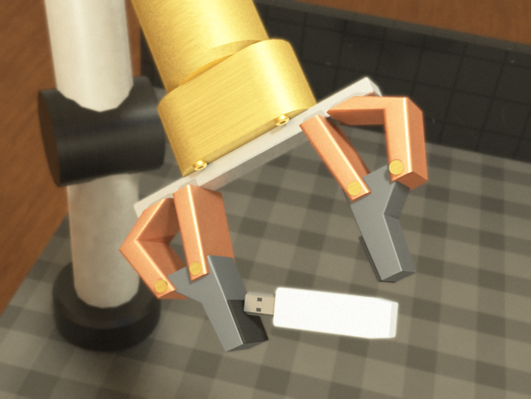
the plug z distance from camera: 27.1 cm
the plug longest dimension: 5.3 cm
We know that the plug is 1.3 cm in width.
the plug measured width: 1.3 cm
